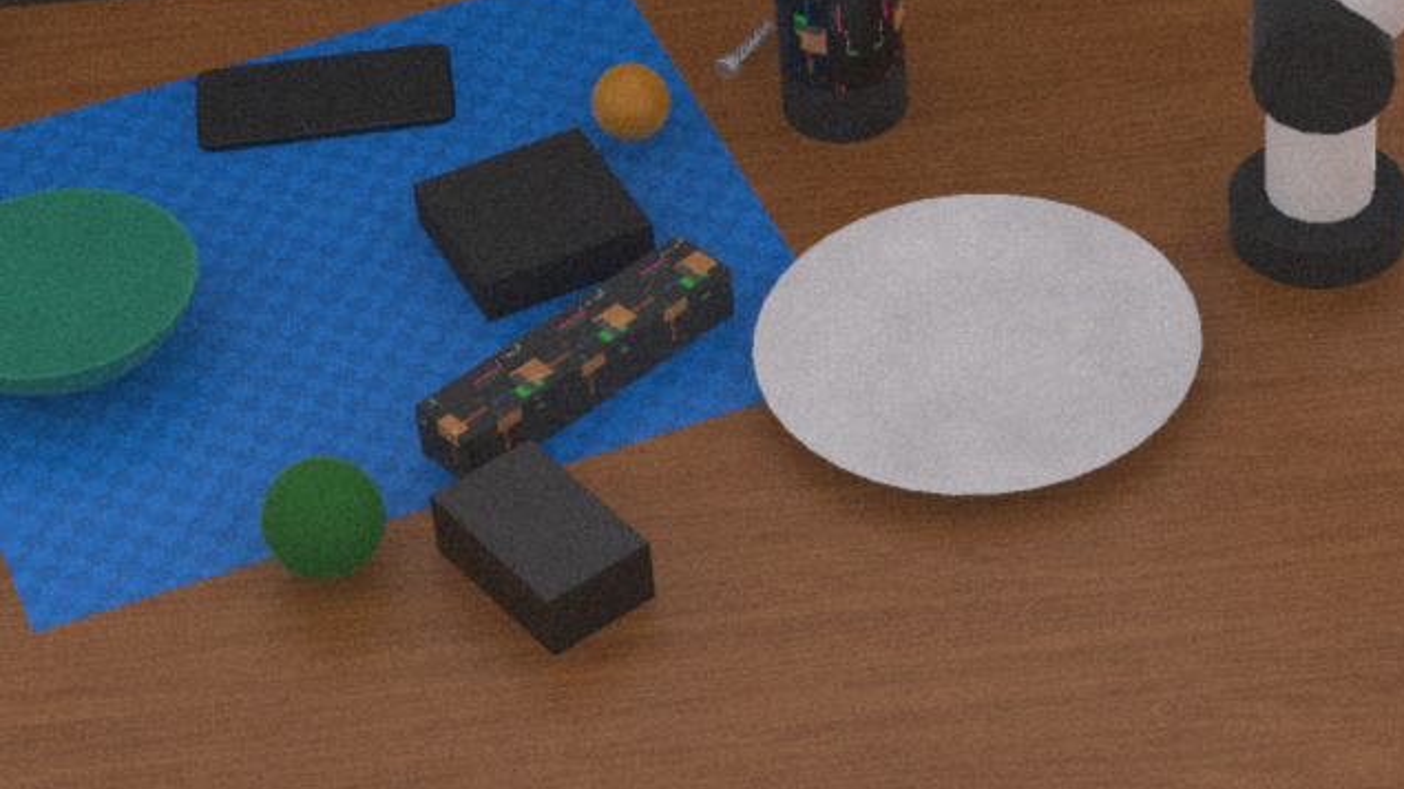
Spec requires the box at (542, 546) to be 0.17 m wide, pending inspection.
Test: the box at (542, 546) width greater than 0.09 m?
Nope.

